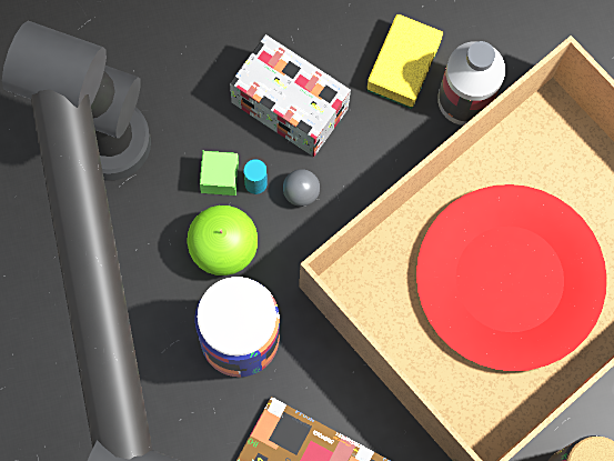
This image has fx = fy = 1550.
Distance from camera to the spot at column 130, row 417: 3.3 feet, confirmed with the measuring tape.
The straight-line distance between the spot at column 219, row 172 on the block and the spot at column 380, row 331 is 0.6 feet.
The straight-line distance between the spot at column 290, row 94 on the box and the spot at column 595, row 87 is 0.8 feet.
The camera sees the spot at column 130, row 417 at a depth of 3.3 feet.
